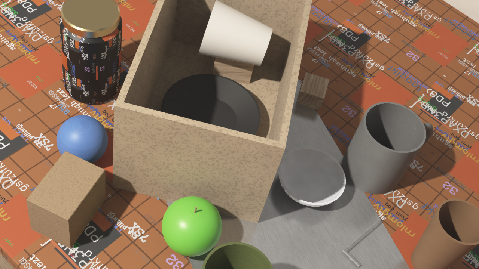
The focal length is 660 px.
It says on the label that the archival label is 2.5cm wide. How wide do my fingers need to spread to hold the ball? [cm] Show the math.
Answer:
Depth ≈ 86.2 cm
Edges: (58, 130), (107, 144)
Size in pixels = √((107 - 58)² + (144 - 130)²) = 51 px
Physical size = depth × size in pixels / focal length = 86.2 × 51 / 660 = 6.7 cm
